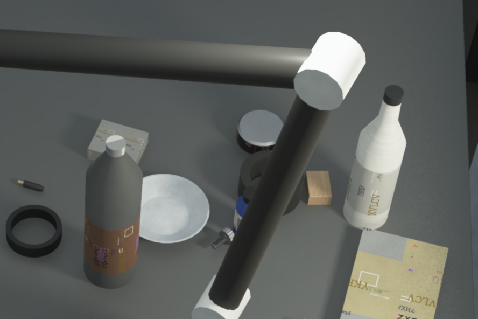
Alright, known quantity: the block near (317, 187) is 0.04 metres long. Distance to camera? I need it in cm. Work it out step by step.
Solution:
True span = 4.0 cm (your figure)
Endpoints: (315, 170), (320, 204)
Apparent span = √((320 − 315)² + (204 − 170)²) = 34 px
Focal length ≈ 1630 px
Depth = focal length × true span / apparent span = 1630 × 4.0 / 34 = 191.8 cm
